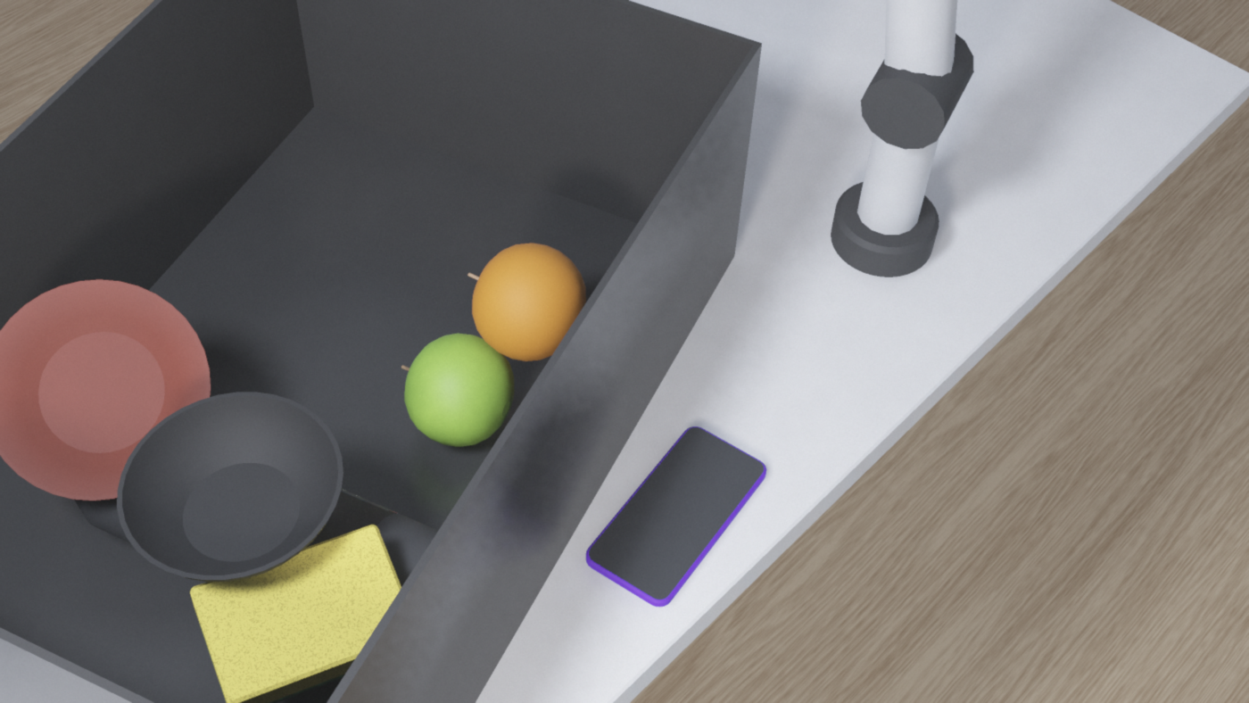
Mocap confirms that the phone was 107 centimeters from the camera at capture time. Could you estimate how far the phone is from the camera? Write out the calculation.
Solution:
Depth ≈ 107.0 cm (as stated)
No estimate is needed, so the answer is 107.0 cm.
